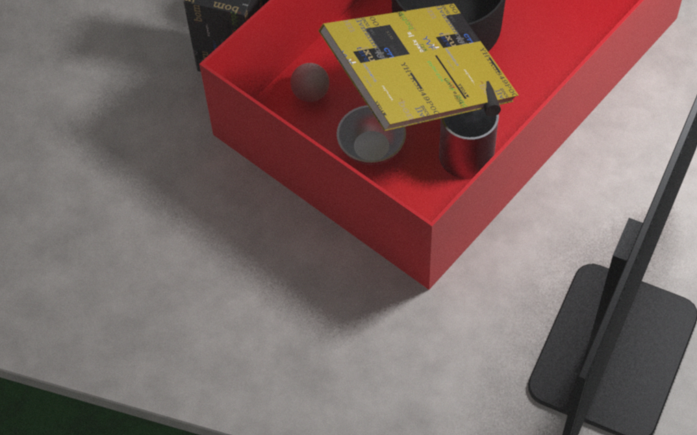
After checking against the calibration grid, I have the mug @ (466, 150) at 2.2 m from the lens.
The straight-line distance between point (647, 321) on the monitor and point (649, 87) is 0.45 m.
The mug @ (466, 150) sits 2.2 m from the camera.
